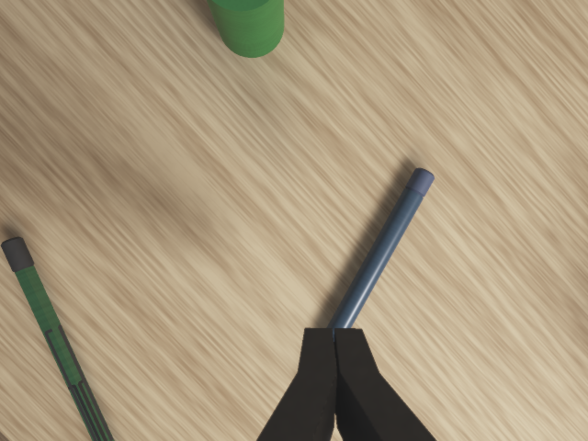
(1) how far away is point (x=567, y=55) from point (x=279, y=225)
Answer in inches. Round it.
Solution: 6
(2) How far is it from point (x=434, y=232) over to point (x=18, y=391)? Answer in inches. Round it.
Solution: 8
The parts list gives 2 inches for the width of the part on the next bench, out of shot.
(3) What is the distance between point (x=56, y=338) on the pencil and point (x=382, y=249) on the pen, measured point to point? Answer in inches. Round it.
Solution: 6
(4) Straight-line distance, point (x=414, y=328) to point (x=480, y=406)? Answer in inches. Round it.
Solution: 2
